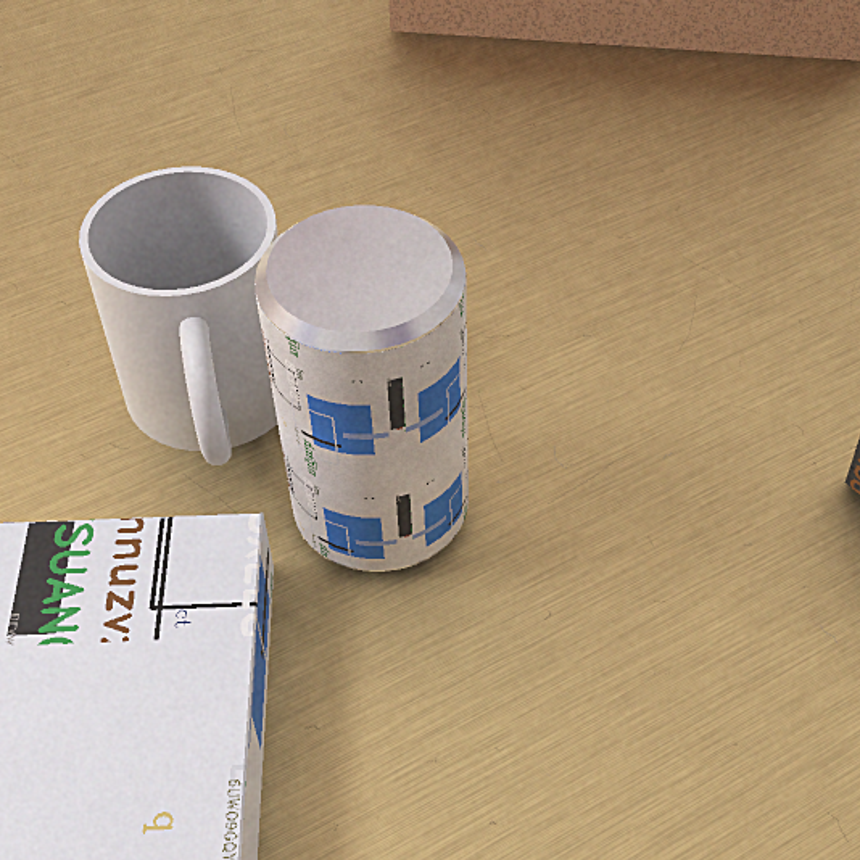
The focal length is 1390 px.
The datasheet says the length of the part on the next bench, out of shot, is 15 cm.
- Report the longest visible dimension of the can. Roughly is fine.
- 13 cm, roughly.
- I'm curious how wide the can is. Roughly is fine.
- roughly 6 cm
